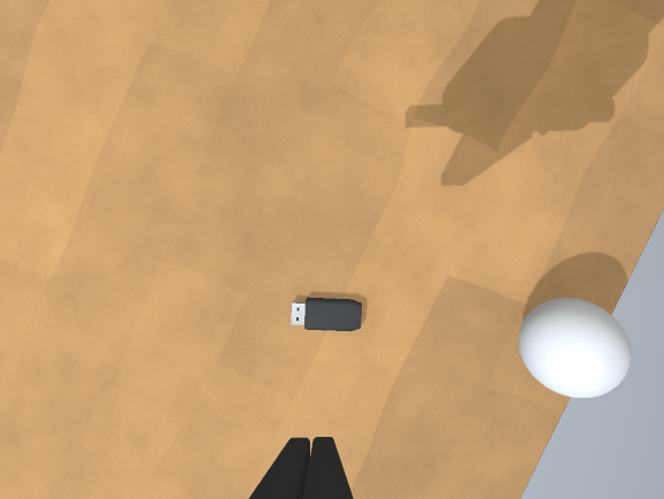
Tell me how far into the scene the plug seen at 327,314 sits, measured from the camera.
I'd estimate 9.7 inches.
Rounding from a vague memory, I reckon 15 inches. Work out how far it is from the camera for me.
Its depth is about 9.7 inches.
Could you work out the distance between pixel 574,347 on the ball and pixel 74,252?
roughly 11.9 inches
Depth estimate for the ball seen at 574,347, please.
About 8 inches from the camera.
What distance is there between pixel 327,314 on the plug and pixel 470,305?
My estimate is 3.7 inches.
